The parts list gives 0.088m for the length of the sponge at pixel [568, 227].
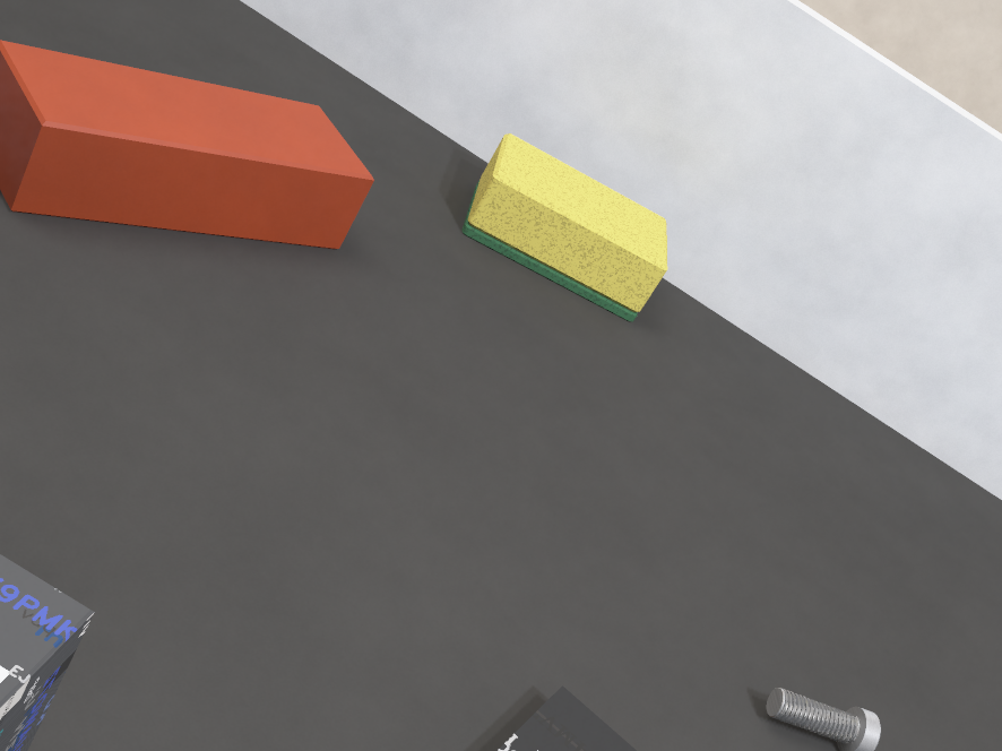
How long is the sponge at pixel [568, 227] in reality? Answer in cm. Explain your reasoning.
True size = 8.8 cm (given)
No estimate is needed, so the answer is 8.8 cm.
